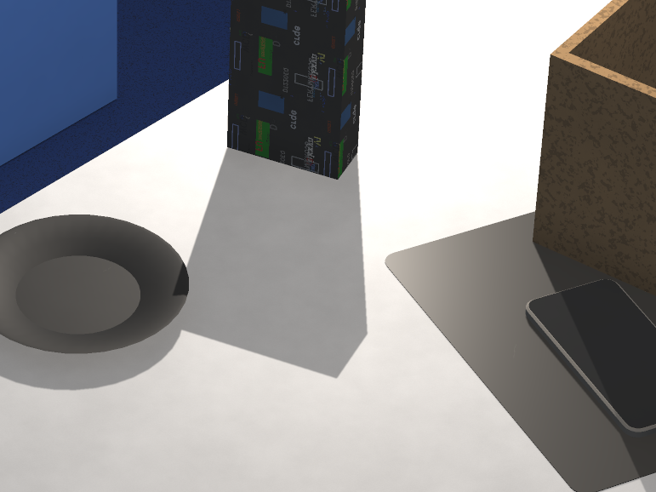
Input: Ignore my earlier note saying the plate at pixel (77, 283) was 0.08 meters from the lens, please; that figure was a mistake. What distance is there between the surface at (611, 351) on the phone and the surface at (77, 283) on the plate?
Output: 0.39 meters
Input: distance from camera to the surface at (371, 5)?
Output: 2.91 meters
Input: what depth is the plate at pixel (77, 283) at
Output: 2.6 meters
